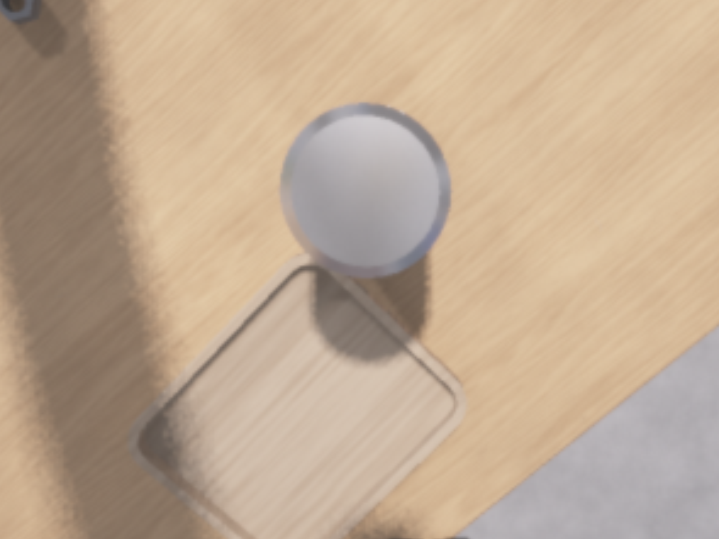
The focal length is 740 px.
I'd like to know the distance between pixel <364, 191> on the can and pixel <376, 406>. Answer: 17.1 centimeters
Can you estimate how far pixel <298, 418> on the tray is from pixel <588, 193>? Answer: 18.2 centimeters
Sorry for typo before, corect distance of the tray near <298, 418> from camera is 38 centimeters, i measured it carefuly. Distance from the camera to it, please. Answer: 38 centimeters
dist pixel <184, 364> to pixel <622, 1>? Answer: 27.5 centimeters
